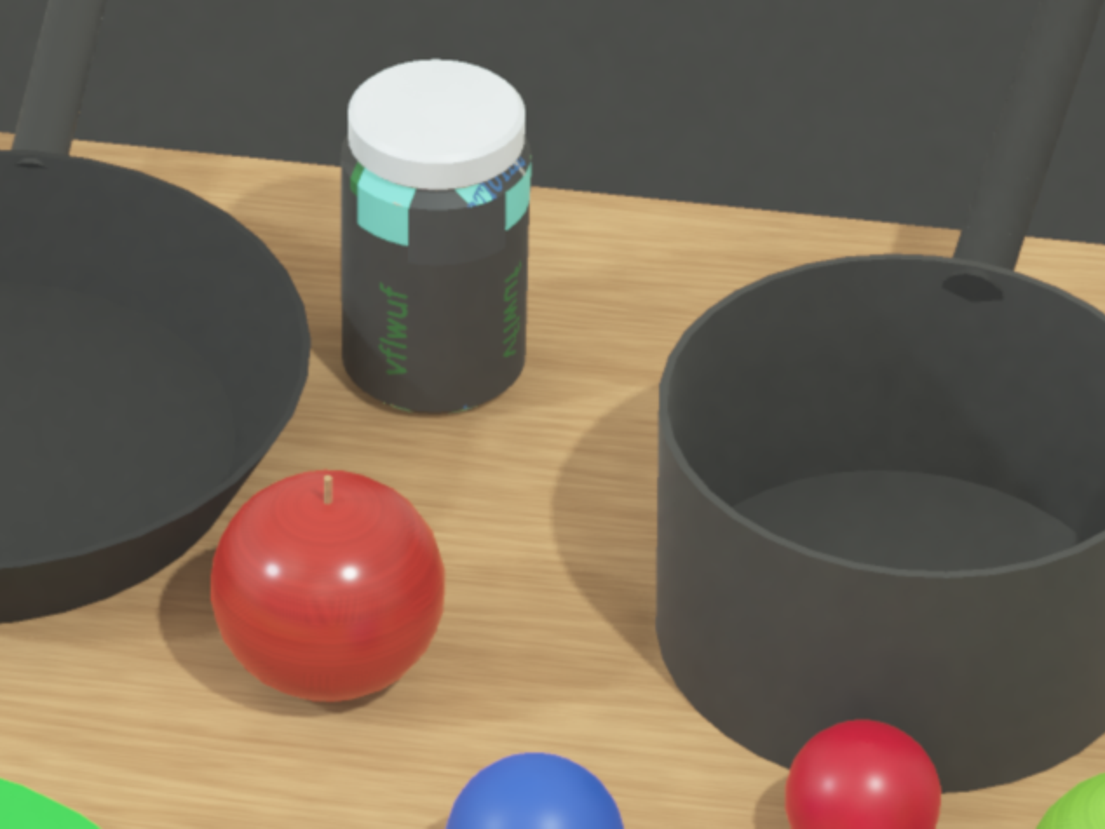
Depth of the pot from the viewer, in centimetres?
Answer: 175 cm
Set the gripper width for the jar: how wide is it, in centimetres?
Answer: 7 cm
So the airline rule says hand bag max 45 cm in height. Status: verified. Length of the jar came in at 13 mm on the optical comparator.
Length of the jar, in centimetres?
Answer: That 13 mm doesn't fit this picture. I'd estimate 13 cm.
